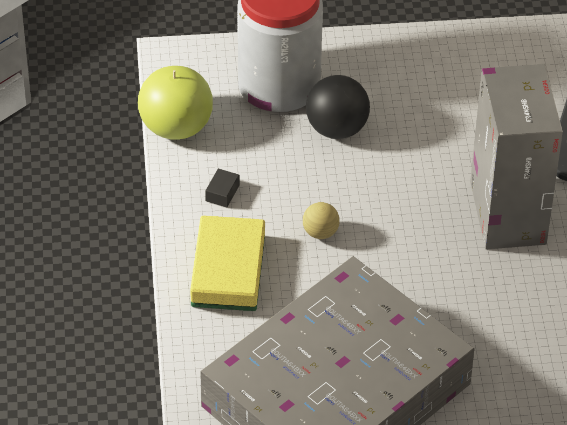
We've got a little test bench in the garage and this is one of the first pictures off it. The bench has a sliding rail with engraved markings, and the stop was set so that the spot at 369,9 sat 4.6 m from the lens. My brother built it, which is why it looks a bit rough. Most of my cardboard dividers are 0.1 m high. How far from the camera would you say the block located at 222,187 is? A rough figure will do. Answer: The depth is 2.8 m.
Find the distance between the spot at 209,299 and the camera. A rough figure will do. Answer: The depth is 2.7 m.
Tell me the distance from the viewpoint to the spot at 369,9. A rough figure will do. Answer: From what you told me, 4.6 m.
